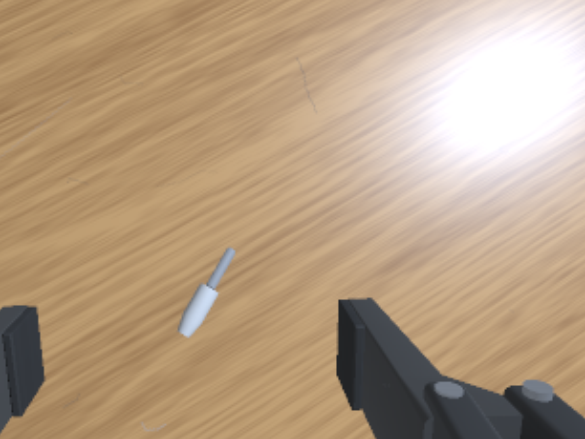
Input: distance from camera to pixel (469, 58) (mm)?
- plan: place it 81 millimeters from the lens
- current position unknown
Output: about 253 millimeters
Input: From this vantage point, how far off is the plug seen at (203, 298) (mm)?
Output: about 201 millimeters
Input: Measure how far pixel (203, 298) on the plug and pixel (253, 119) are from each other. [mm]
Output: about 79 millimeters
